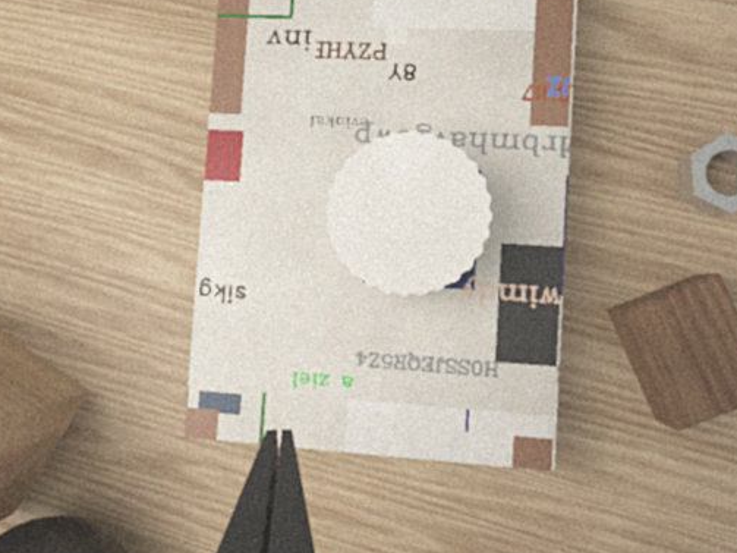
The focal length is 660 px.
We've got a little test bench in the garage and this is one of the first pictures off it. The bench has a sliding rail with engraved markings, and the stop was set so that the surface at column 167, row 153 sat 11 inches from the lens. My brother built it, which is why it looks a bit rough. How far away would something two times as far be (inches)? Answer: 22 inches
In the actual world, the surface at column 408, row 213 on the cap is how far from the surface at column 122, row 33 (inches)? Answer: 6.5 inches
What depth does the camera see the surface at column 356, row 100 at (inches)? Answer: 9.7 inches
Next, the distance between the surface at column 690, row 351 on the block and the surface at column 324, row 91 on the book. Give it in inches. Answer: 6.4 inches
